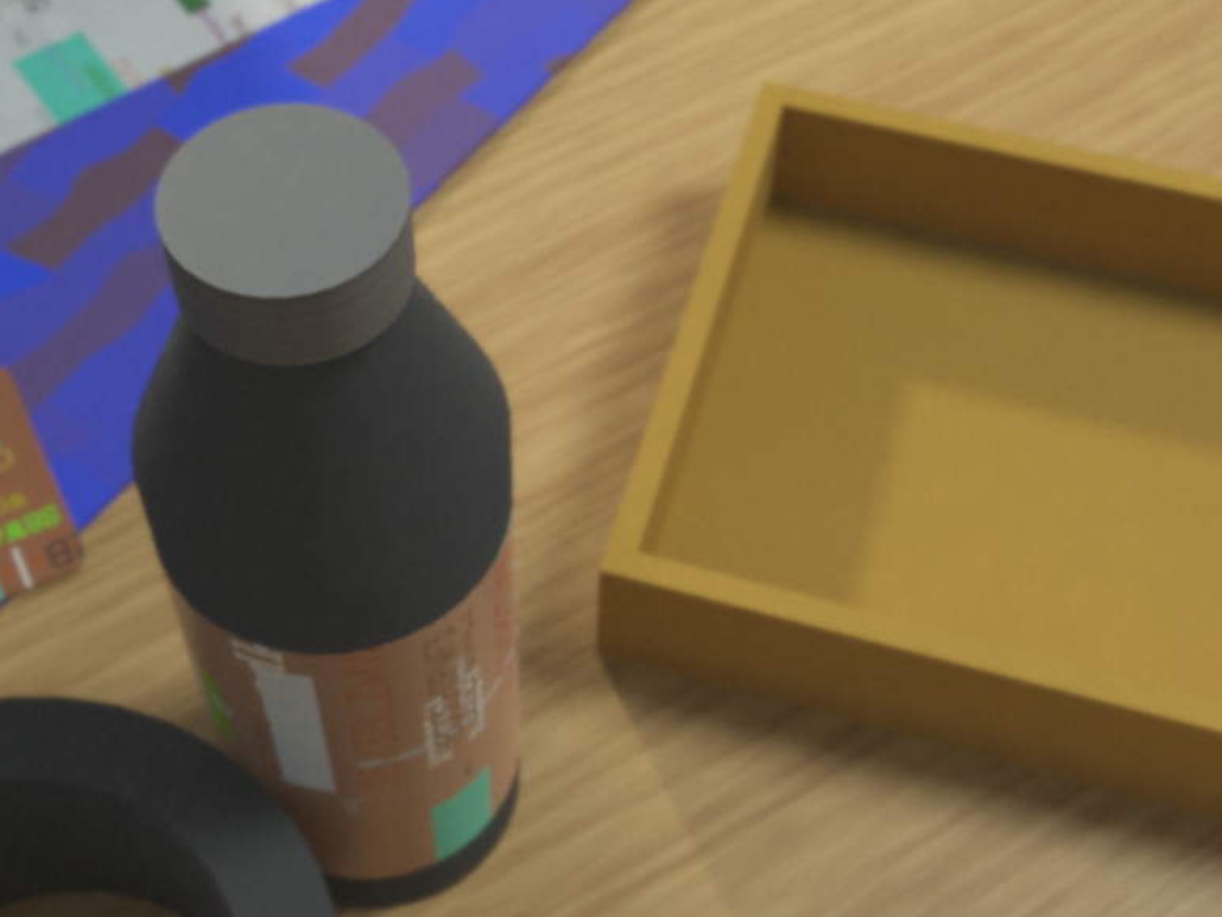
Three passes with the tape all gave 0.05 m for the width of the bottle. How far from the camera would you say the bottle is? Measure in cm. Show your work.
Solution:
Physical size = 5.0 cm (as stated)
Endpoints: (159, 558), (512, 451)
Size in the image = √((512 - 159)² + (558 - 451)²) = 369 px
Focal length ≈ 2000 px
Distance from the camera = focal length × physical size / size in the image = 2000 × 5.0 / 369 = 27.1 cm
